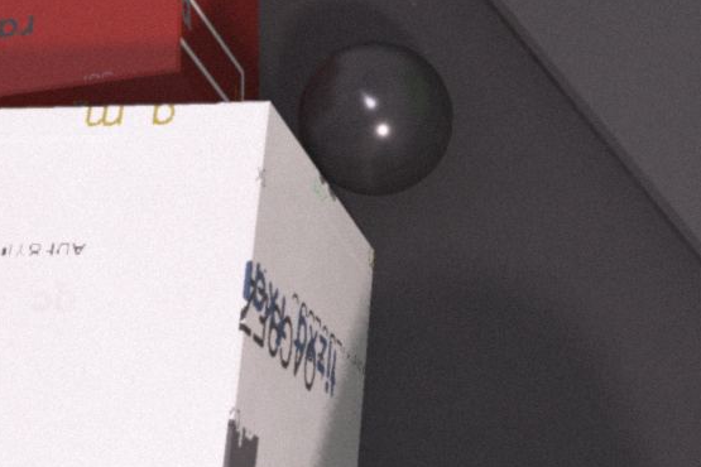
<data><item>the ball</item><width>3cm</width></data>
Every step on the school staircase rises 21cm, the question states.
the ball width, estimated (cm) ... 3
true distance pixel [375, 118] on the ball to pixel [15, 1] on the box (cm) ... 7
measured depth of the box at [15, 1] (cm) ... 29
